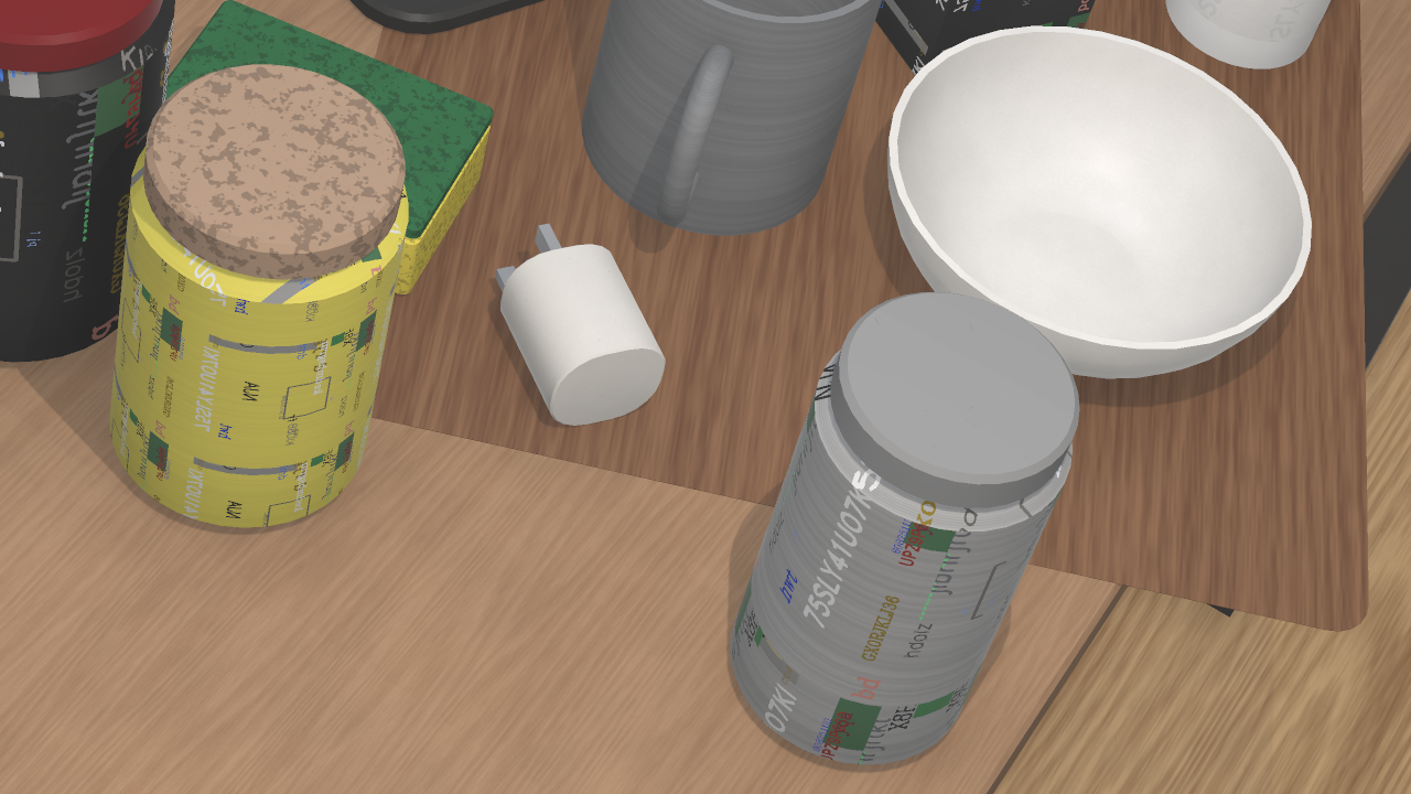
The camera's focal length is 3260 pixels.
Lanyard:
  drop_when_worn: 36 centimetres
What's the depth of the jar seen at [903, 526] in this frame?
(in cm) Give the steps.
Real span ≈ 7.5 cm
Edge pixels: (786, 476), (1019, 580)
Apparent span = sqrt((1019 - 786)^2 + (580 - 476)^2) = 255 px
Distance from the camera = focal length * real span / apparent span = 3260 * 7.5 / 255 = 95.9 cm
